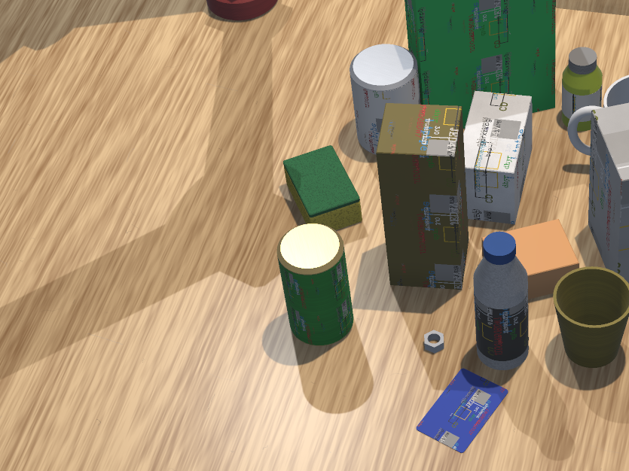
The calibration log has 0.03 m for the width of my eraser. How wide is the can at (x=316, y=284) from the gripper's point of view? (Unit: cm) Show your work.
Depth: about 162.5 cm
Edges: (283, 290), (348, 279)
Apparent span = sqrt((348 - 283)^2 + (290 - 279)^2) = 66 px
Focal length: about 1650 px
True span = depth * apparent span / focal length = 162.5 * 66 / 1650 = 6.5 cm
